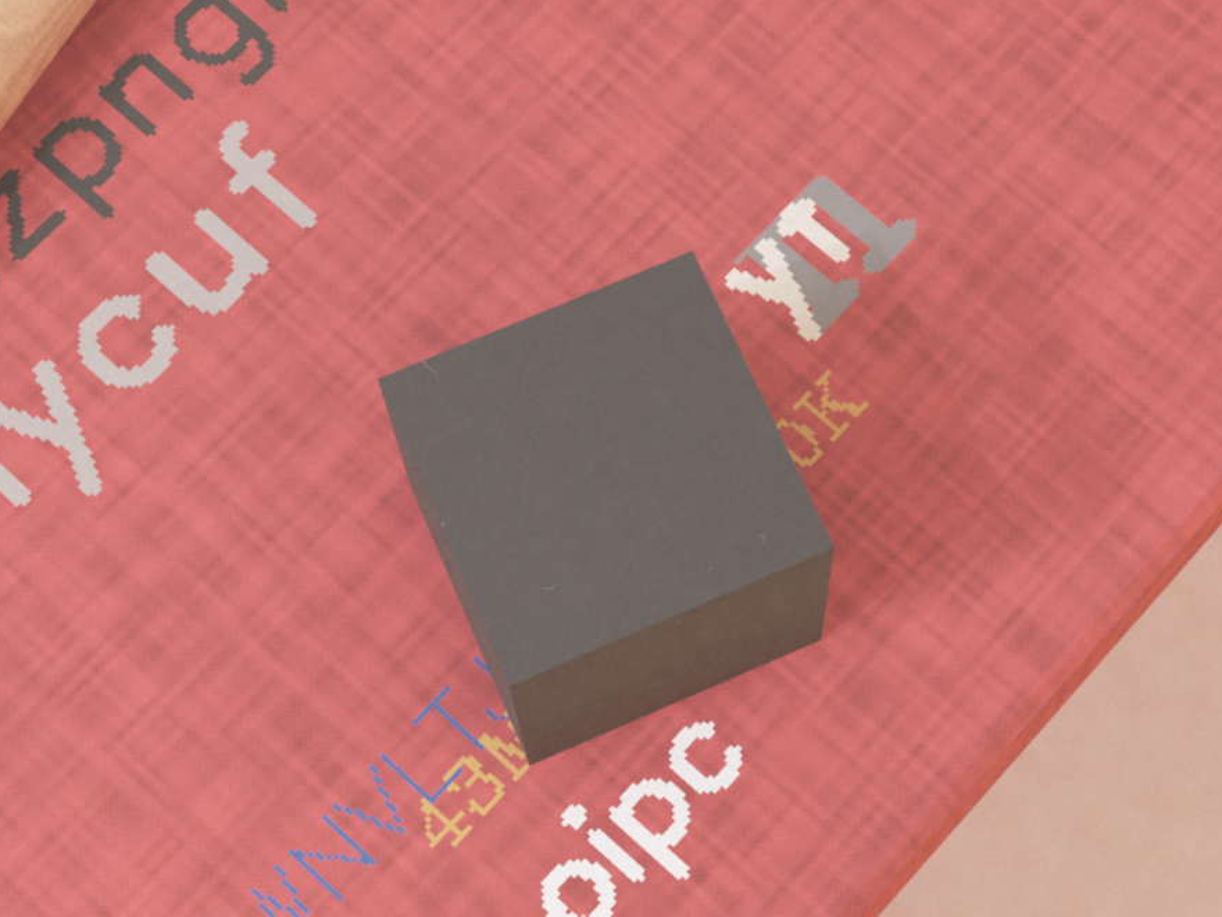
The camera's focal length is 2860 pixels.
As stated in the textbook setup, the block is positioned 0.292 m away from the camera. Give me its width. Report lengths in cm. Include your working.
Distance from the camera = 29.2 cm (given)
Edges: (449, 574), (779, 432)
Apparent span = √((779 - 449)² + (574 - 432)²) = 359 px
Actual span = distance from the camera · apparent span / focal length = 29.2 · 359 / 2860 = 3.7 cm
